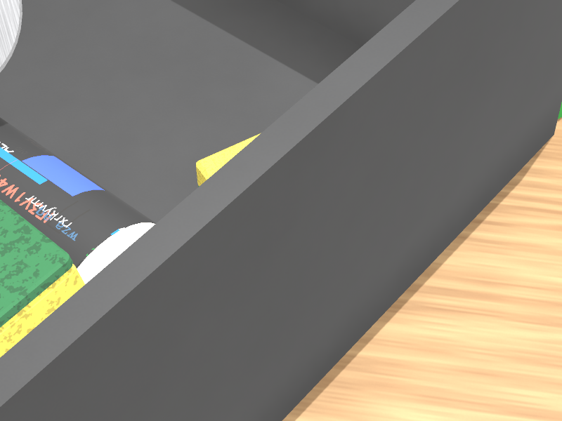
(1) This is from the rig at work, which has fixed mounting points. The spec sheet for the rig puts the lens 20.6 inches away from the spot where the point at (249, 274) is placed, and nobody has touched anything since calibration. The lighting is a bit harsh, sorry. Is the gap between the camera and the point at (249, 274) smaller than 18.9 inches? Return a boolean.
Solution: false
